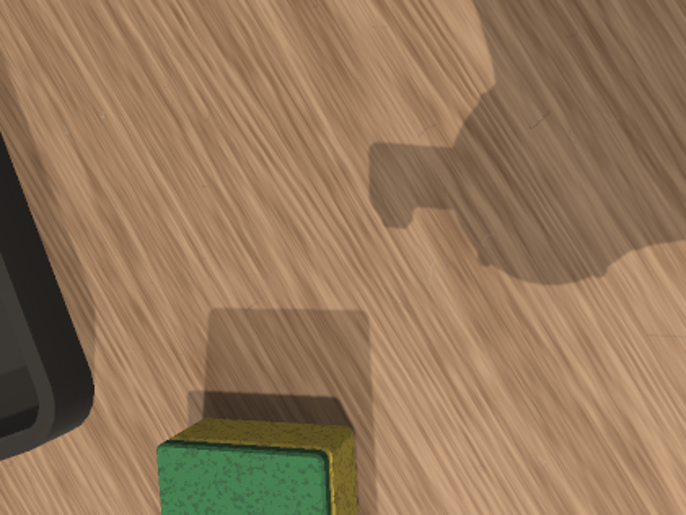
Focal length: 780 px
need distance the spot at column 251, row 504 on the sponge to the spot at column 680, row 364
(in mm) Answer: The direct distance between the spot at column 251, row 504 on the sponge and the spot at column 680, row 364 works out to 154 mm.
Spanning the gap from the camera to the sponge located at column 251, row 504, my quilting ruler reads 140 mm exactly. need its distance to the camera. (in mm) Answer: The distance between the lens and the sponge located at column 251, row 504 is 140 mm.
